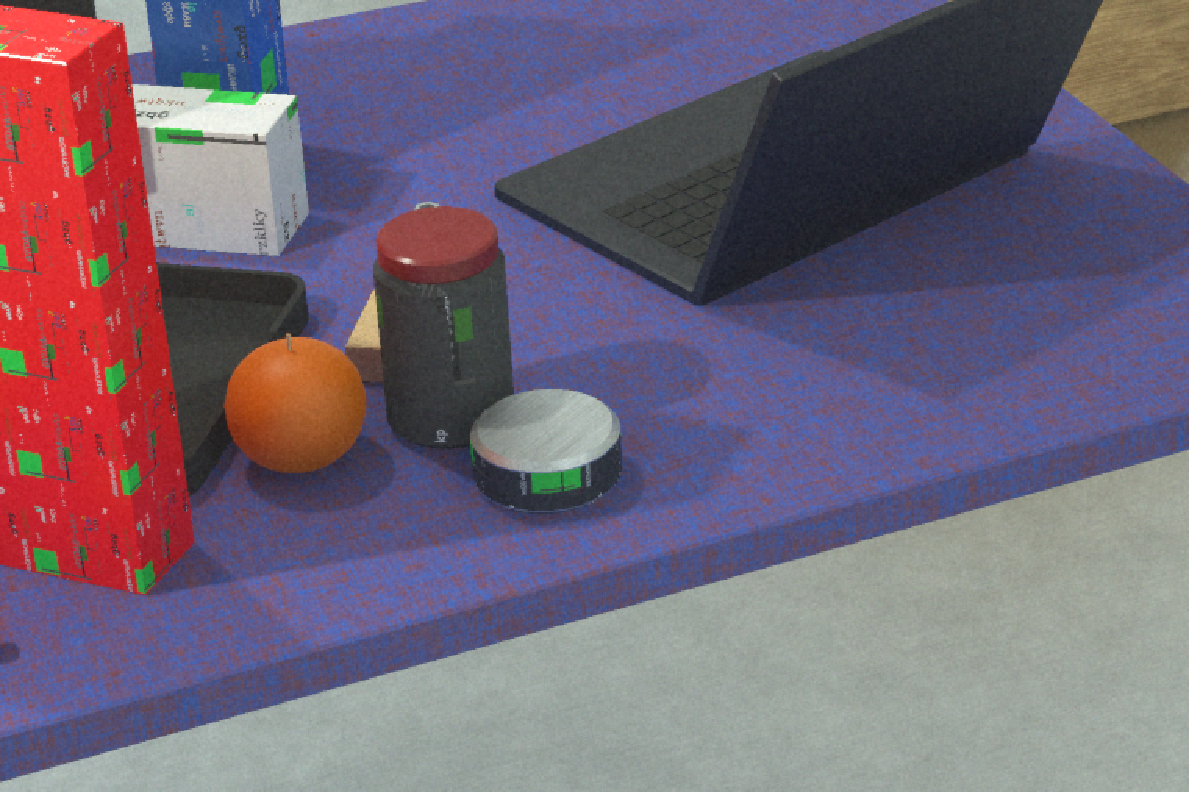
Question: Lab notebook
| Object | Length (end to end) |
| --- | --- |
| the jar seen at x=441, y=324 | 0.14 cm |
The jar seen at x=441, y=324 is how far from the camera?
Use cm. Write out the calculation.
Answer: 0.14 cm can't be right, so I'll go by the picture.
Actual span ≈ 13.9 cm
Endpoints: (434, 206), (452, 446)
Apparent span = √((452 − 434)² + (446 − 206)²) = 241 px
Focal length ≈ 2650 px
Depth = focal length × actual span / apparent span = 2650 × 13.9 / 241 = 152.8 cm
